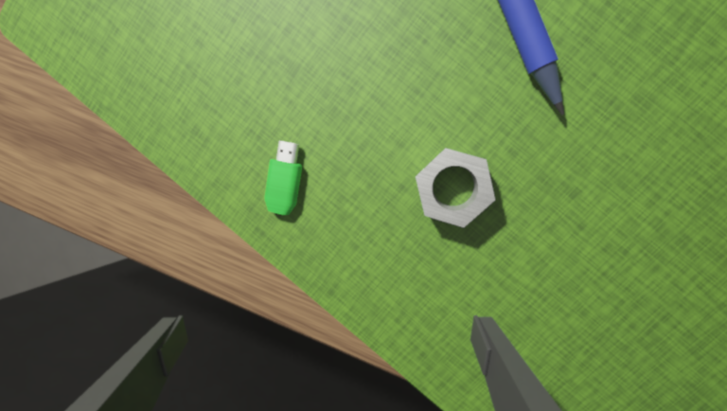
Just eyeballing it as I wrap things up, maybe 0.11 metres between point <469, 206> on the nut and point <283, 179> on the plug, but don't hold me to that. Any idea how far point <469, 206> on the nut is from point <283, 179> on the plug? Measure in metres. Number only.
0.093
